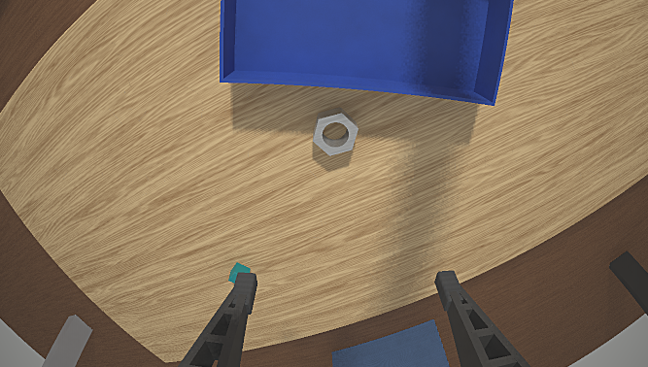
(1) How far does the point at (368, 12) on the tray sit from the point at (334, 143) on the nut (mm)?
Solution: 130
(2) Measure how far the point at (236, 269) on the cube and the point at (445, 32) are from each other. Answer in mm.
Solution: 360
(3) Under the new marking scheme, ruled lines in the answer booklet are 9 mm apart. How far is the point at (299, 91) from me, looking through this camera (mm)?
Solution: 297
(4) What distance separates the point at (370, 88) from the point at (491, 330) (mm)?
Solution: 207
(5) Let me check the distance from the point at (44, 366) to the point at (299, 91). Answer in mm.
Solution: 2778
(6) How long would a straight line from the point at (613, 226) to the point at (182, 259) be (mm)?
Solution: 2604
